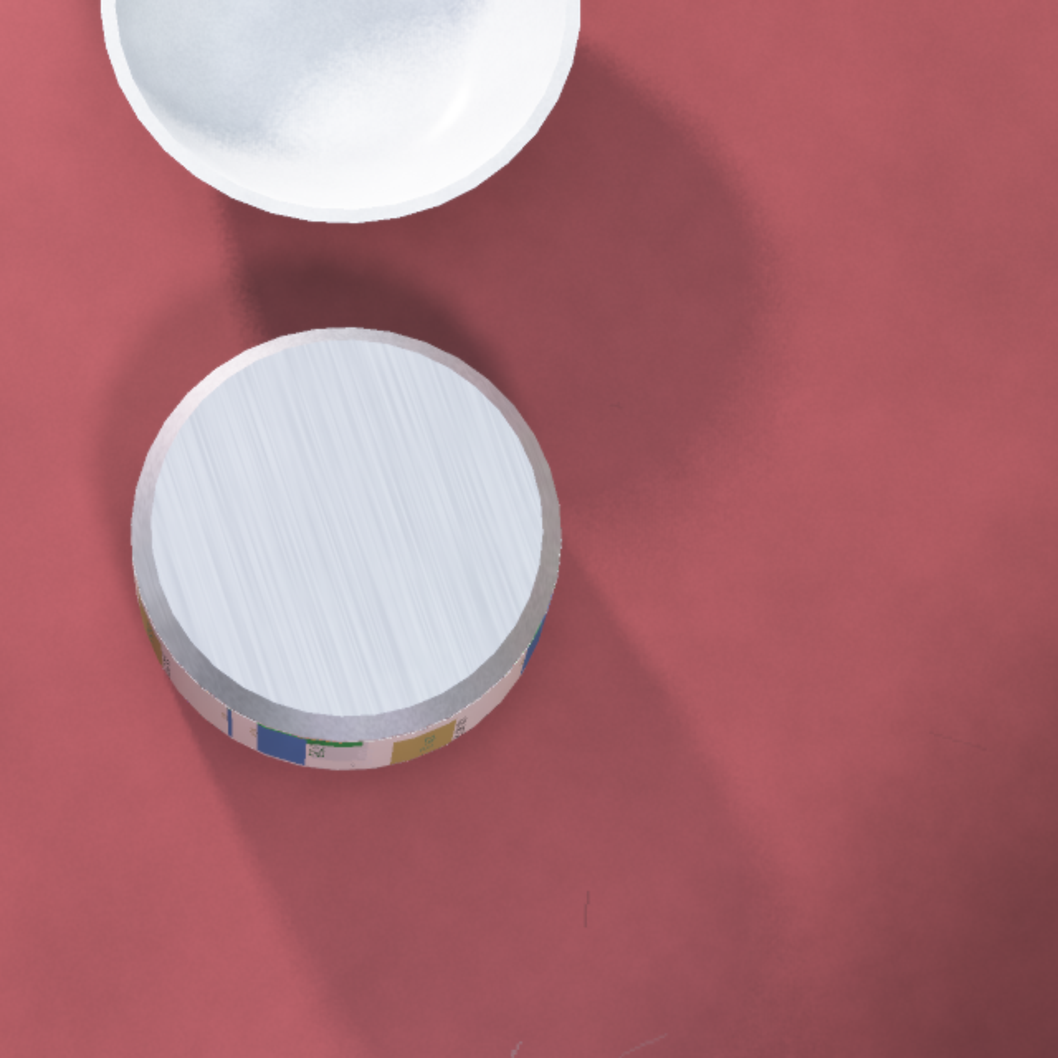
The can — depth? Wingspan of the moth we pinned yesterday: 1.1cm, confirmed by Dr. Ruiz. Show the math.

Actual size ≈ 8.4 cm
Endpoints: (138, 487), (547, 608)
Size in the image = √((547 - 138)² + (608 - 487)²) = 427 px
Focal length ≈ 3720 px
Depth = focal length · actual size / size in the image = 3720 · 8.4 / 427 = 73.2 cm
